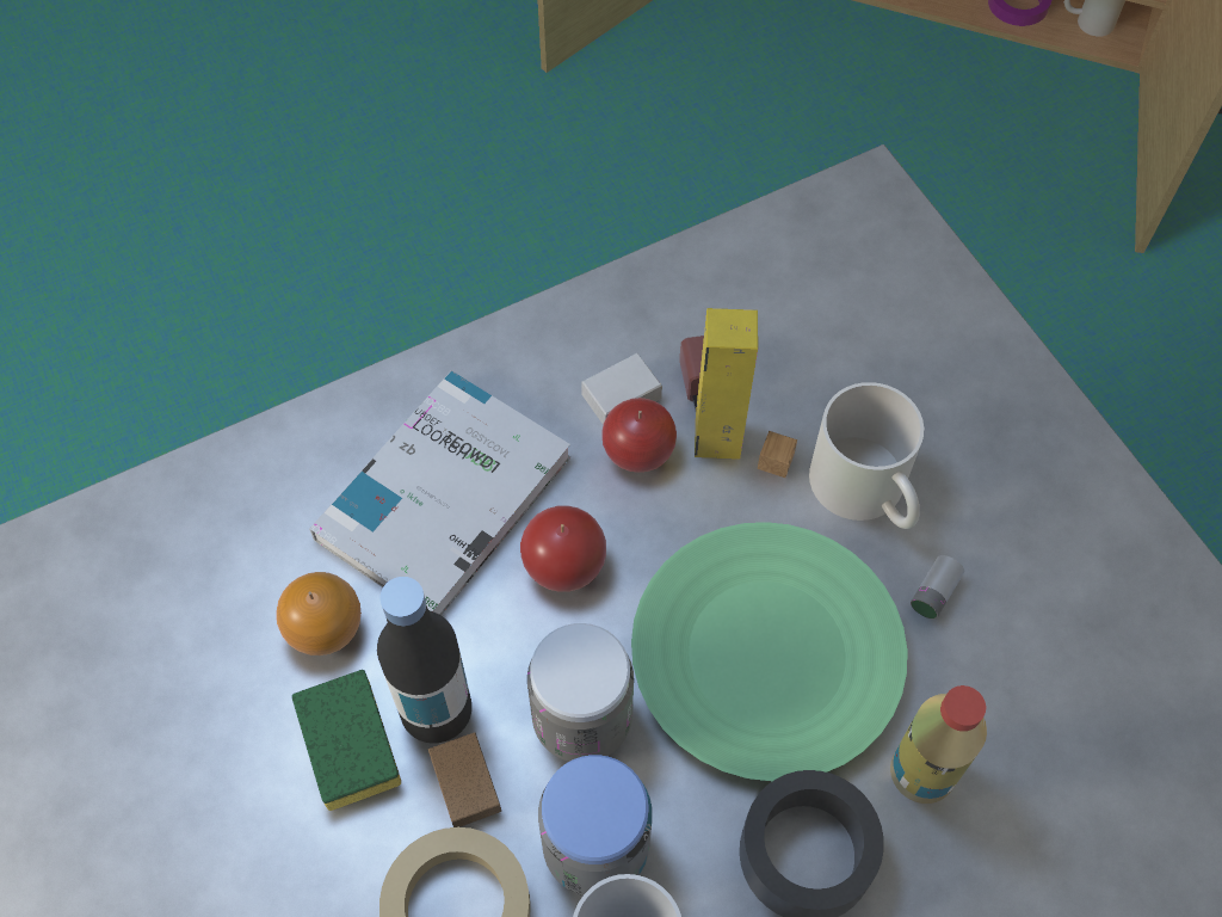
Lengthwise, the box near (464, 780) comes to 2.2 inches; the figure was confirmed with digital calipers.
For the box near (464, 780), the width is 1.3 inches.
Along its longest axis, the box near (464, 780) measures 2.2 inches.
